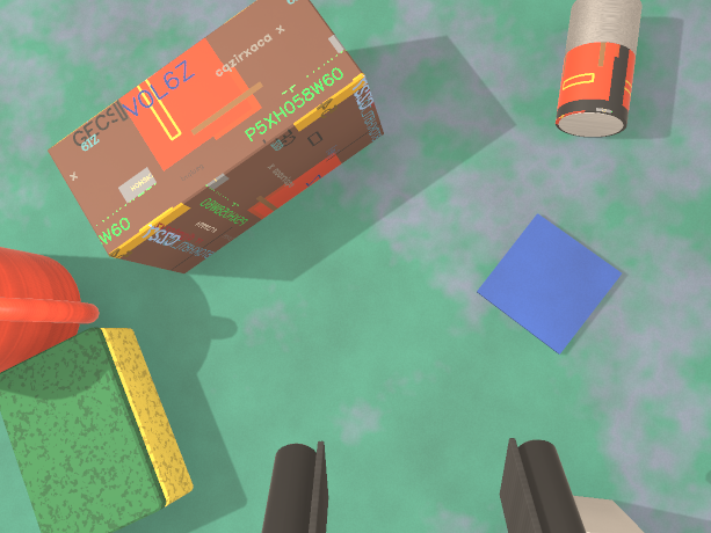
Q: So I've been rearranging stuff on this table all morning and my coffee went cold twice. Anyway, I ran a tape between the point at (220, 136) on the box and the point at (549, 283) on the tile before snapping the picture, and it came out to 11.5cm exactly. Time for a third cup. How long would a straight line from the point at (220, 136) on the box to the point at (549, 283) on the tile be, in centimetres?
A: 11.5cm
